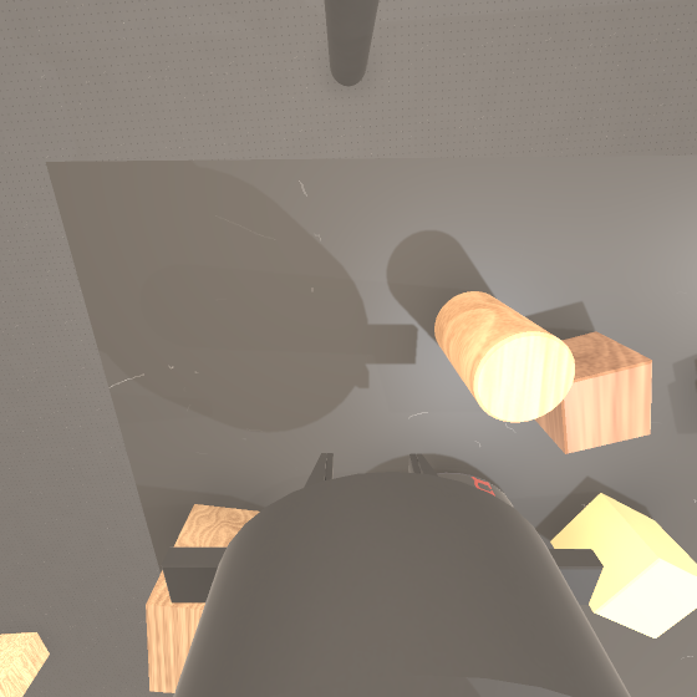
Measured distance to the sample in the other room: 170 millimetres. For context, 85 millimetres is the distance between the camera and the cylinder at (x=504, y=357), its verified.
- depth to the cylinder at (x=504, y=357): 85 millimetres
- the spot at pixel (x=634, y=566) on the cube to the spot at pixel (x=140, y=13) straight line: 958 millimetres
